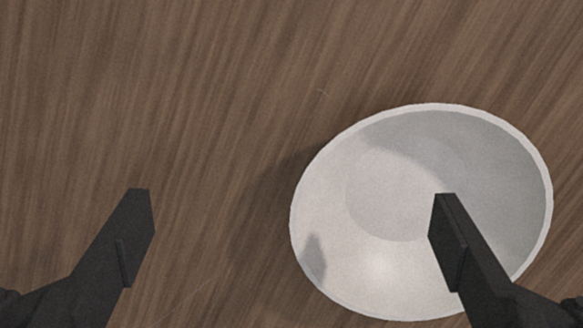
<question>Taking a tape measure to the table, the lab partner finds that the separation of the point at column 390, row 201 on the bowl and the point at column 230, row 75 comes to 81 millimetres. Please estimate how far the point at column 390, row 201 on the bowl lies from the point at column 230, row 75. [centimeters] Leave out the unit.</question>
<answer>8.1</answer>
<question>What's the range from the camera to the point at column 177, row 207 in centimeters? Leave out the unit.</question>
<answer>20</answer>
